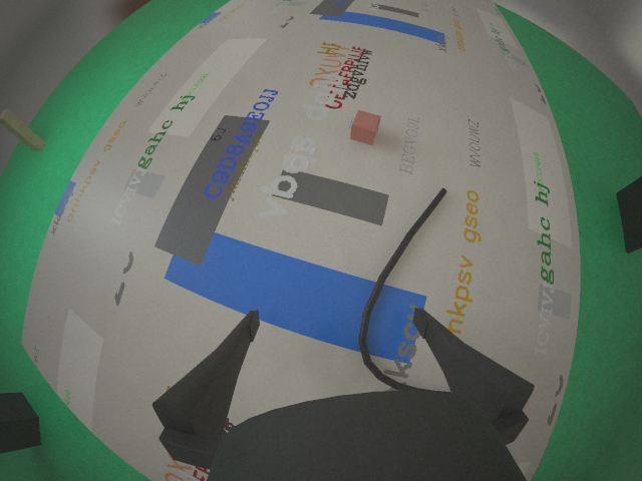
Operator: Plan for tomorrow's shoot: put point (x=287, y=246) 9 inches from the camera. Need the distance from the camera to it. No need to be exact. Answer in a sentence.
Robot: Point (x=287, y=246) has a depth from the camera of 7 inches.
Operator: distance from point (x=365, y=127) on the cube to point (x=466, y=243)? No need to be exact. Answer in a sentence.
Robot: The 3D distance between point (x=365, y=127) on the cube and point (x=466, y=243) comes to 5 inches.
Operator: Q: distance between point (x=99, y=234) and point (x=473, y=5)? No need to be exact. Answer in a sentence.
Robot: The distance from point (x=99, y=234) to point (x=473, y=5) is 32 inches.
